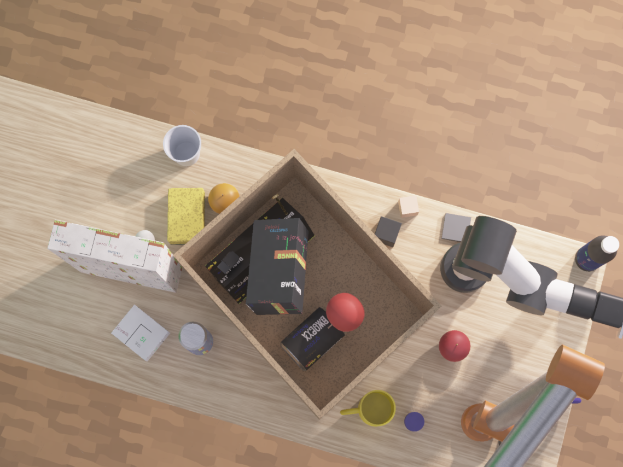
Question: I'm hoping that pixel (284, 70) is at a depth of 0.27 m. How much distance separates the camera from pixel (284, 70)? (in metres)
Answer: 3.11

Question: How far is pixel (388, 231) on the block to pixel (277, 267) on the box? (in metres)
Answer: 0.27

